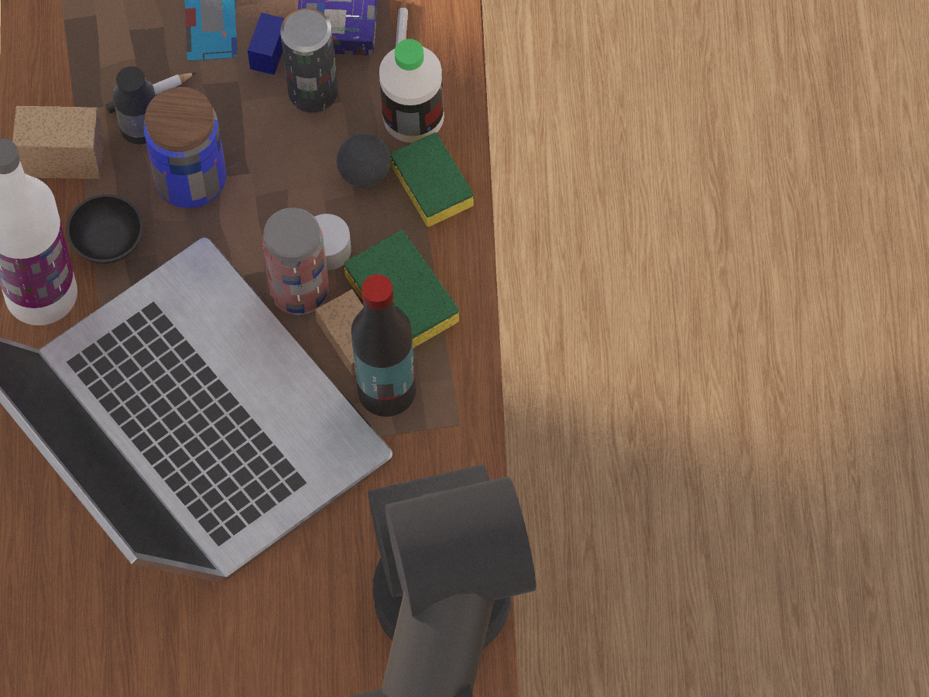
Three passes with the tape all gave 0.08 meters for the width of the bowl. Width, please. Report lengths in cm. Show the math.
True span = 8.0 cm (from the question)
Answer: 8.0 cm
